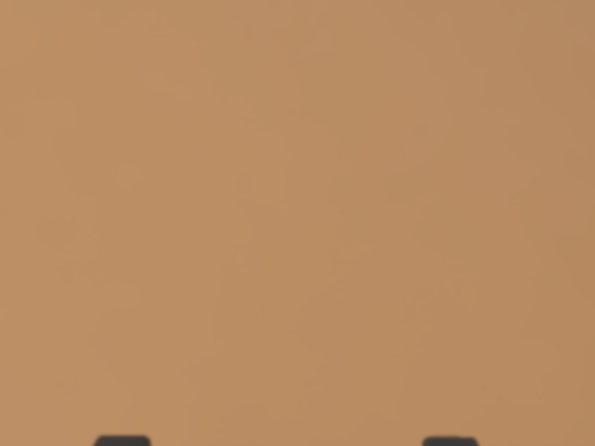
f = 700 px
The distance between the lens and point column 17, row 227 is 14.8 cm.
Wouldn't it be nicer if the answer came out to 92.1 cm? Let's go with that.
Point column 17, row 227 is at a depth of 14.8 cm.
